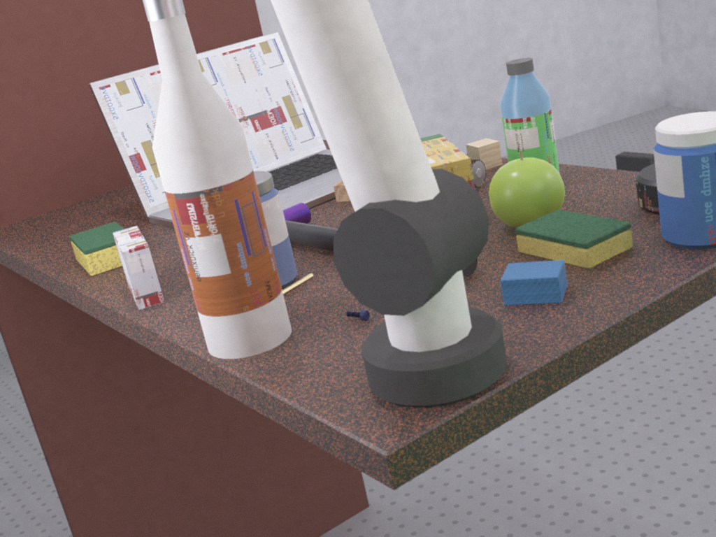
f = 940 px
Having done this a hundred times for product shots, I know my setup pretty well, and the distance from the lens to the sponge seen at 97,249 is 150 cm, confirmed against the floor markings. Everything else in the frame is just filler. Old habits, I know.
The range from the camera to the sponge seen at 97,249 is 150 cm.
